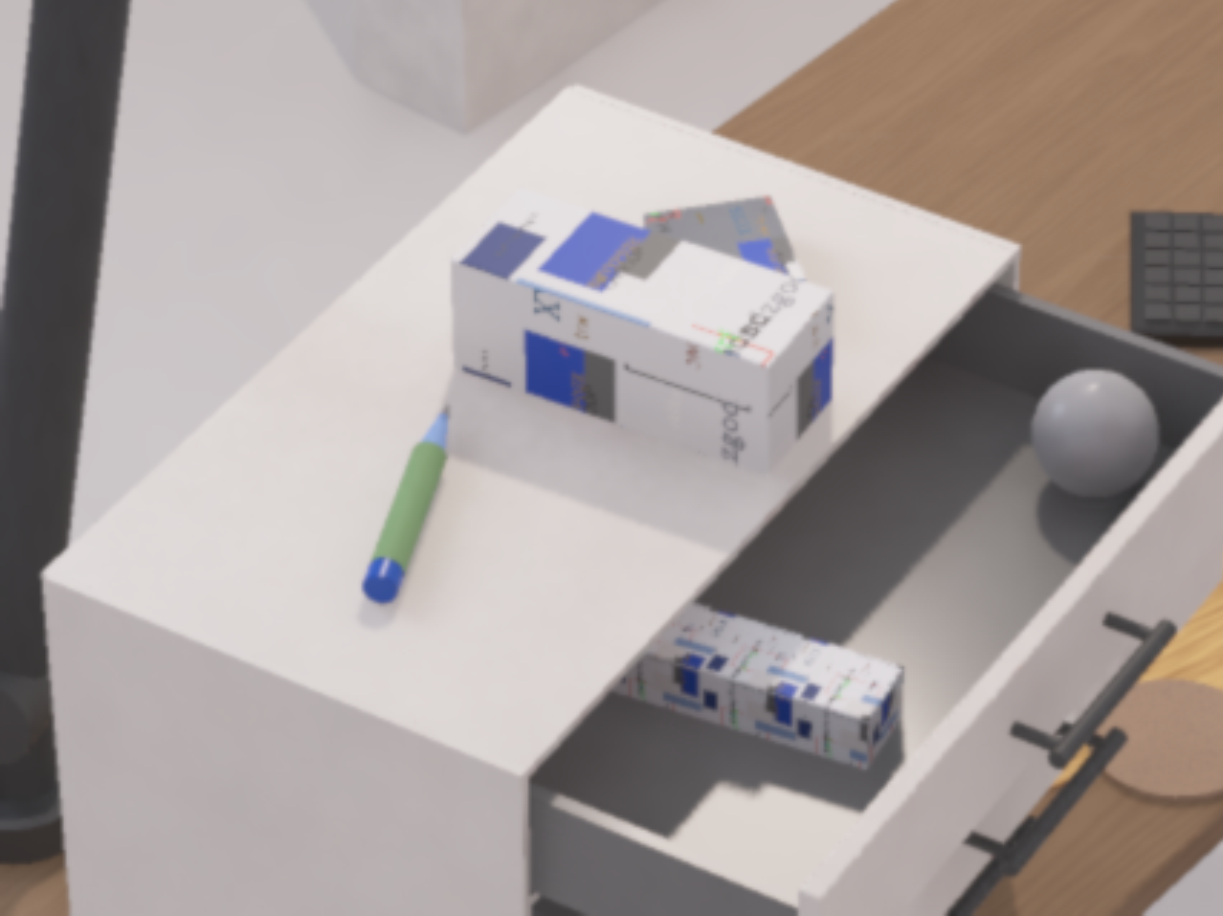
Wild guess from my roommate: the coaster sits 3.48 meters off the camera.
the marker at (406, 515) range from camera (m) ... 2.98
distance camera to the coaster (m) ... 3.52
